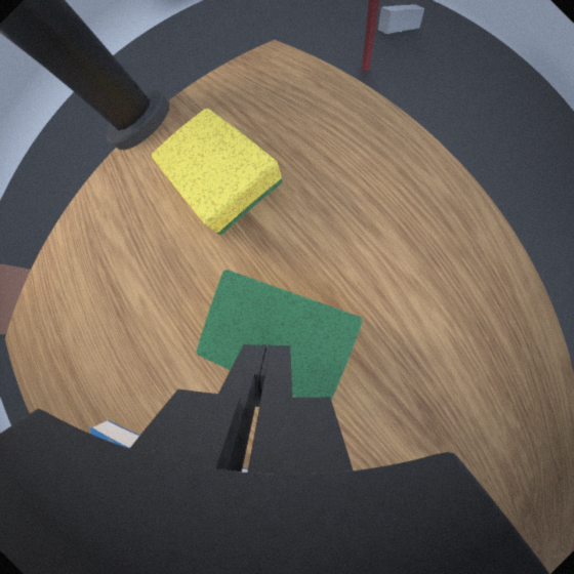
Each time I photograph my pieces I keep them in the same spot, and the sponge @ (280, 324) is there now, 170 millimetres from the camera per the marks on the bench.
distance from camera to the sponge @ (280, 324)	170 millimetres.
